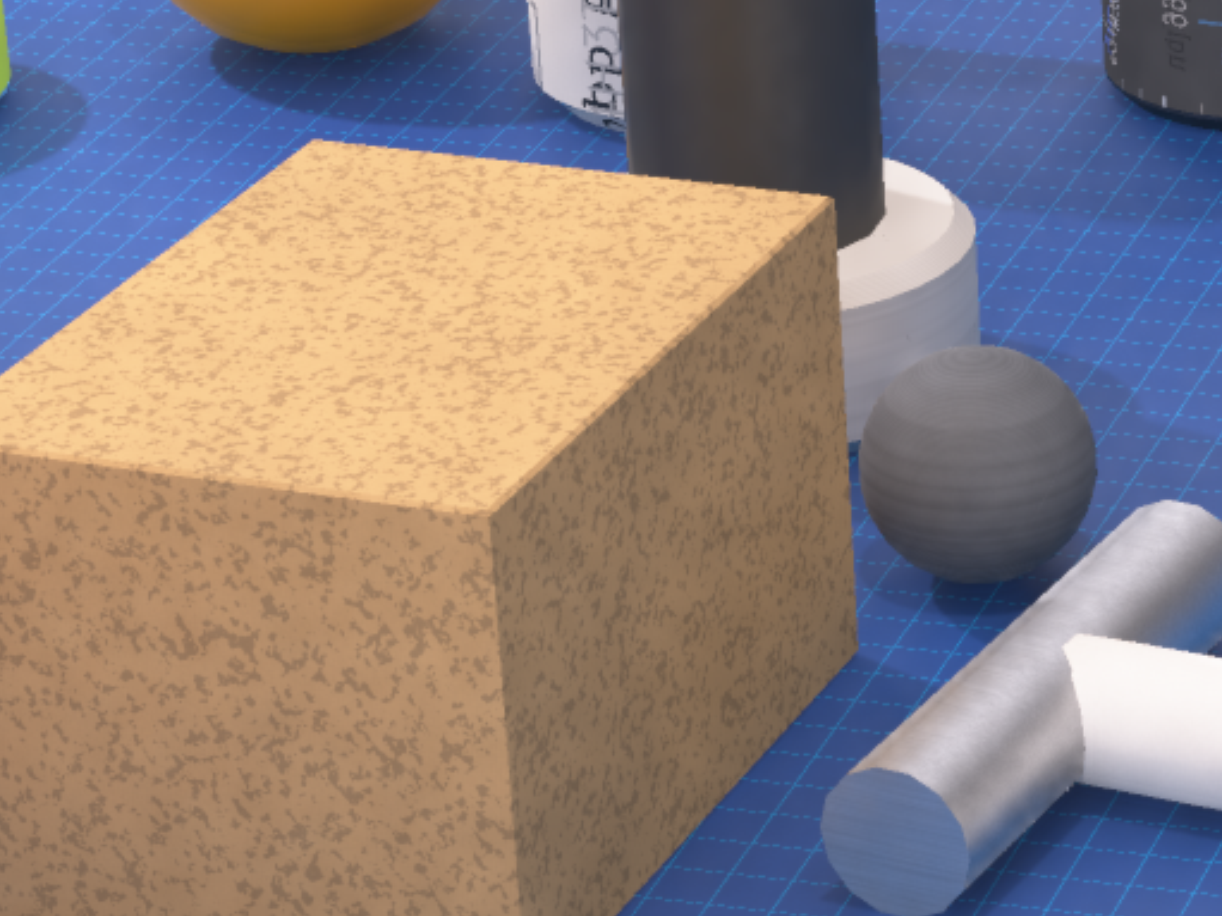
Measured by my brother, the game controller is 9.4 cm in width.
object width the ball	4.2 cm
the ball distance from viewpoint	104.6 cm
